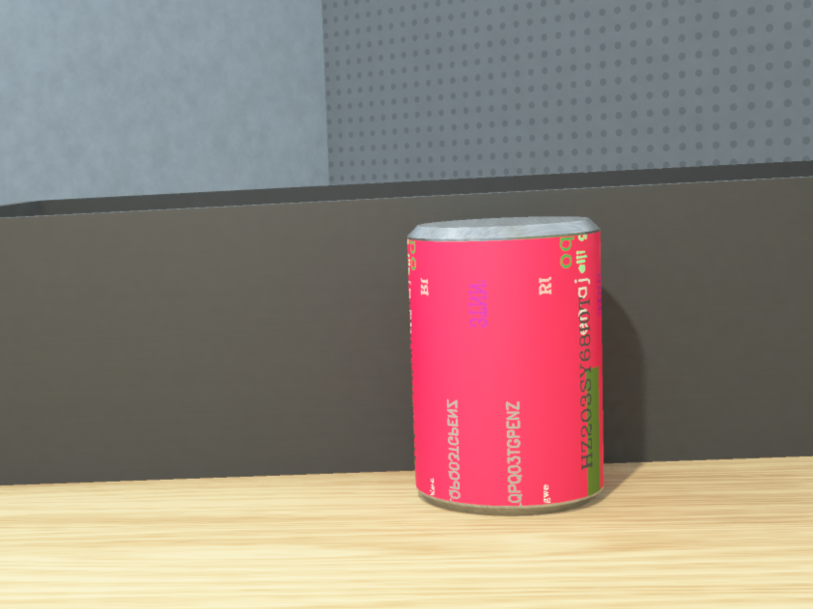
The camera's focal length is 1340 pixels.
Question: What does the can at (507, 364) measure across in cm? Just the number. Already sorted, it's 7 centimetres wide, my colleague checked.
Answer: 7

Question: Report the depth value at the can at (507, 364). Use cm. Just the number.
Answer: 48.4

